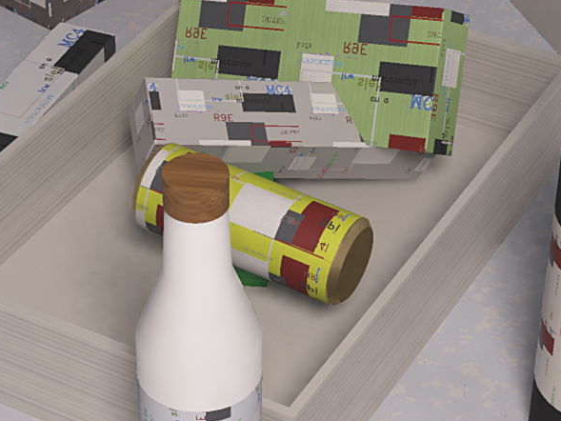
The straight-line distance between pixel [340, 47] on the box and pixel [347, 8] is 2.4 cm.
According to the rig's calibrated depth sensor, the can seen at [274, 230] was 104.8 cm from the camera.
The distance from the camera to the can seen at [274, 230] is 104.8 cm.
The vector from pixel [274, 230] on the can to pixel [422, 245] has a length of 8.2 cm.
